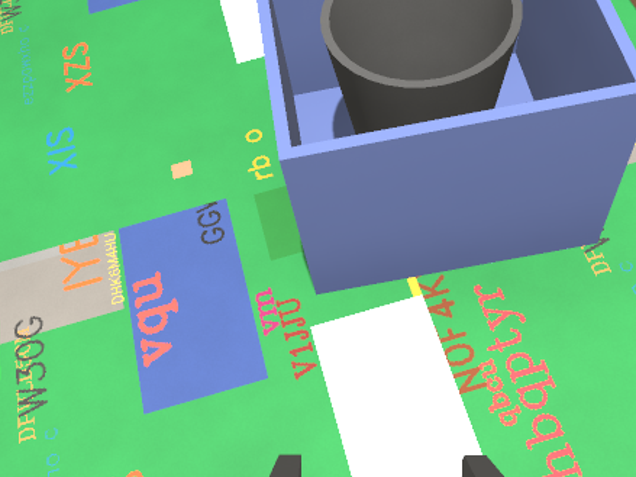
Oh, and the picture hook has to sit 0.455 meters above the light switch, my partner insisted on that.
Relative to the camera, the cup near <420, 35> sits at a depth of 0.293 meters.
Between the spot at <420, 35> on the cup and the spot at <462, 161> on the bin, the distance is 0.081 meters.
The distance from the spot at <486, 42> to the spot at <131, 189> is 0.161 meters.
